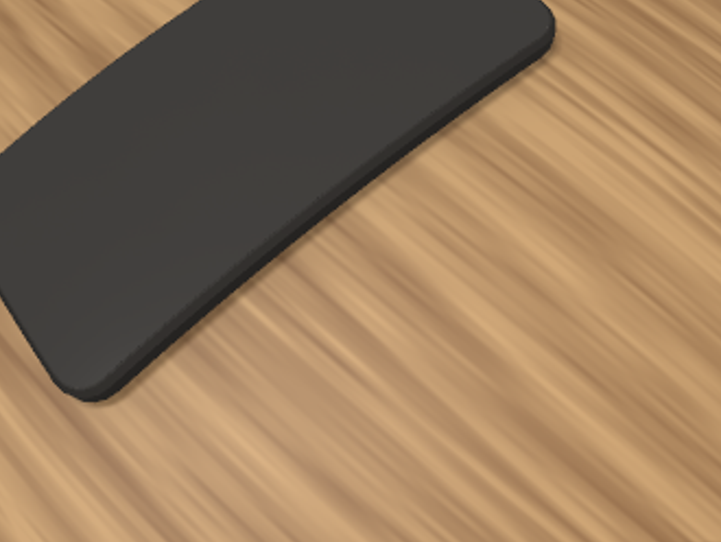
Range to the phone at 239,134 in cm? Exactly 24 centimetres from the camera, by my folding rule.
24 cm
